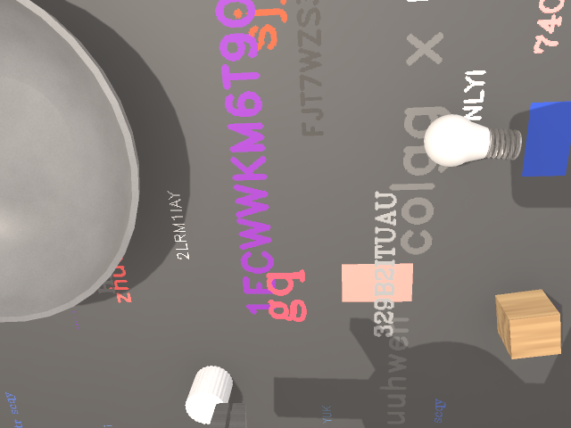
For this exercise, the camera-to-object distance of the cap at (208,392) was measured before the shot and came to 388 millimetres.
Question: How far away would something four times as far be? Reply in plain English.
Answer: That would be 1552 millimetres.

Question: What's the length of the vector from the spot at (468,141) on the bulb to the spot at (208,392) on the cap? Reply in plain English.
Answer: The Euclidean distance from the spot at (468,141) on the bulb to the spot at (208,392) on the cap measures 262 millimetres.

